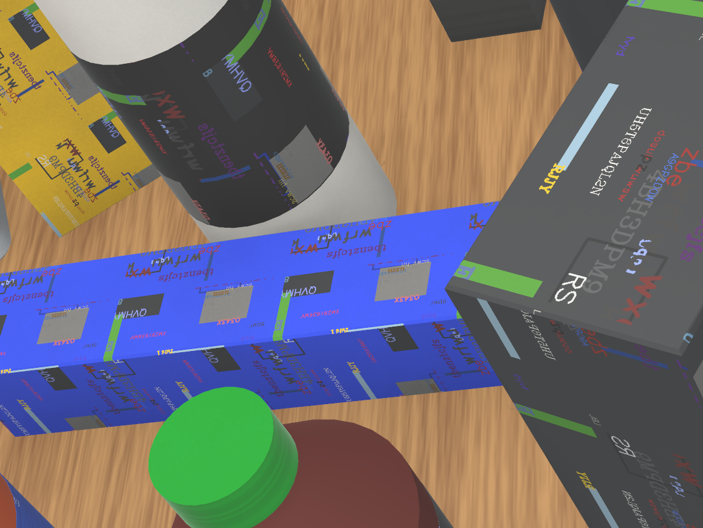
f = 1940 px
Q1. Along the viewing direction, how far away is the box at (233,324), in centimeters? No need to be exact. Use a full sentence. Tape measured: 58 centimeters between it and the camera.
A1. The z-distance from the camera to the box at (233,324) is 58 centimeters.

